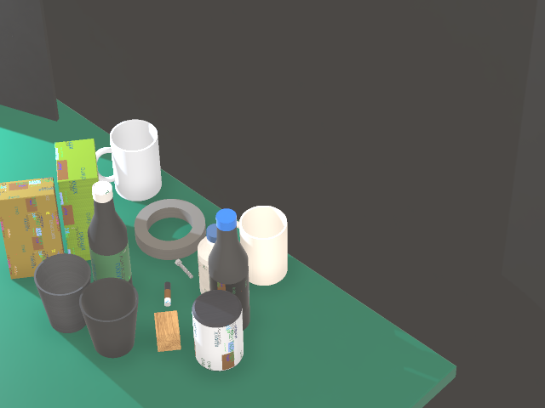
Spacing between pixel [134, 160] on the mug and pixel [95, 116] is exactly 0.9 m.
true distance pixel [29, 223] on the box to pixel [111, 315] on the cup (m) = 0.2
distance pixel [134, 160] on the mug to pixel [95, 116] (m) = 0.9
